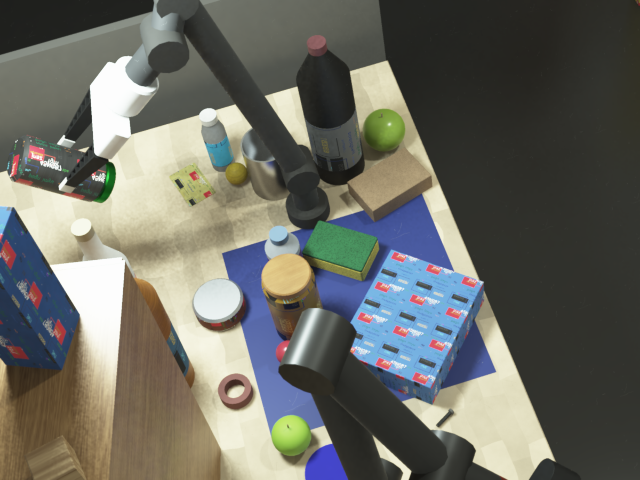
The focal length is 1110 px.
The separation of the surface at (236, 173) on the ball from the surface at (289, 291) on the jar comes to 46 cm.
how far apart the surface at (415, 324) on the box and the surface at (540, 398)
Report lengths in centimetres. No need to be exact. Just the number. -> 125
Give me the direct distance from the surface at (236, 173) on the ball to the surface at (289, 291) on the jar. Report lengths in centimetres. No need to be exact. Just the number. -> 46
